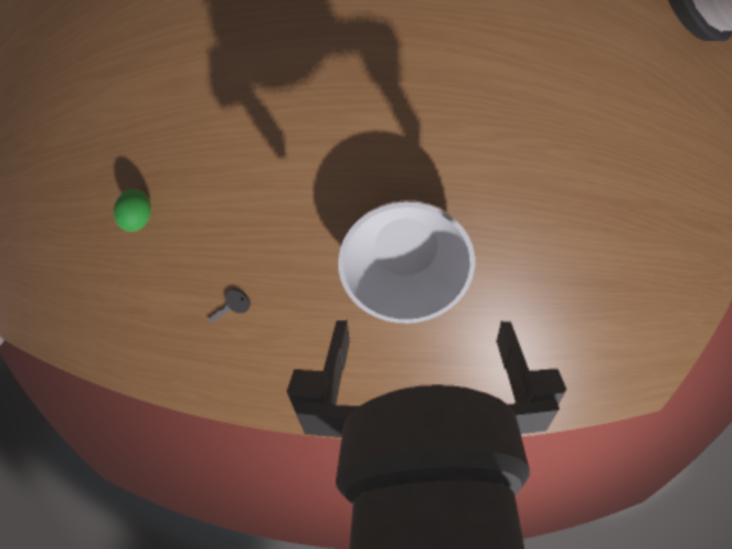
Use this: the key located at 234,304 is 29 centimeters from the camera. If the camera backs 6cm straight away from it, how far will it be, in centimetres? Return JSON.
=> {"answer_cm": 35}
